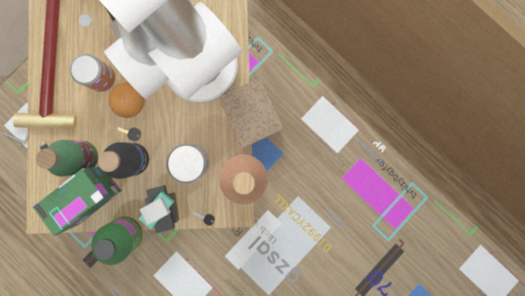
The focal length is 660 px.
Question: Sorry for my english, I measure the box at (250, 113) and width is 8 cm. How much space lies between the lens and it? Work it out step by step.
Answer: True size: about 8.0 cm, as given
Opposite edges: (229, 122), (271, 103)
Size in the image = sqrt((271 - 229)^2 + (122 - 103)^2) = 46 px
Distance = focal length * true size / size in the image = 660 * 8.0 / 46 = 114.8 cm
